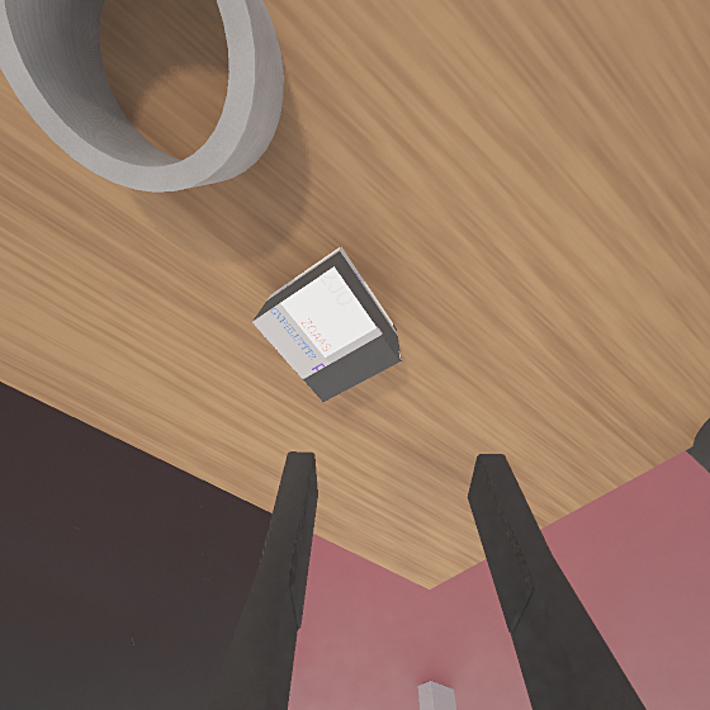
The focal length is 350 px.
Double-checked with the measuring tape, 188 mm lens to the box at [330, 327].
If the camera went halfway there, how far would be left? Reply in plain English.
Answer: Going by the figure you gave, it's 94 mm.
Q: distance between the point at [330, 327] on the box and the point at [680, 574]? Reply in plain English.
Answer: The straight-line distance between the point at [330, 327] on the box and the point at [680, 574] is 2098 mm.
